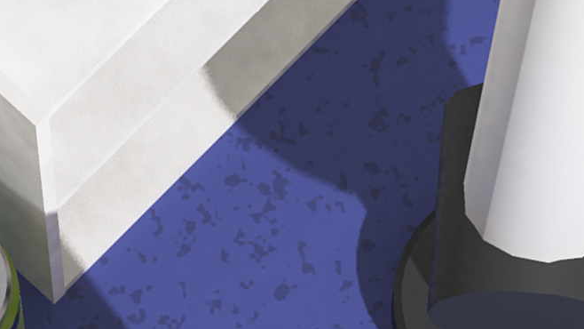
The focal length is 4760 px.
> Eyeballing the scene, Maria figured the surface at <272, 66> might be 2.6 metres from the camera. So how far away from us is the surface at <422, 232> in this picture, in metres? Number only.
2.39
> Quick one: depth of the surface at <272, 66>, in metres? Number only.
2.44
